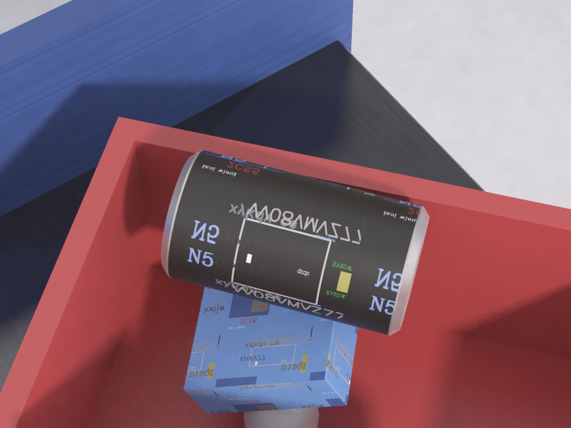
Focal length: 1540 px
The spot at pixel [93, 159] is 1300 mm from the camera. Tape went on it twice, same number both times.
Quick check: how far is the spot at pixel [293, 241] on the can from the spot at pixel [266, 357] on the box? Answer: 108 mm
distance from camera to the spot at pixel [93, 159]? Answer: 1300 mm
